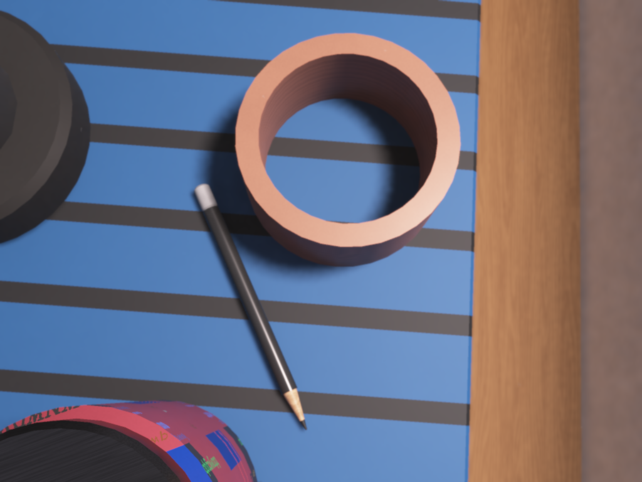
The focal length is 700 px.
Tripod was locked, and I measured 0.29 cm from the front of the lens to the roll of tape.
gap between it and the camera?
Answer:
It looks closer to 32.9 cm, so I'd double-check that 0.29 cm.
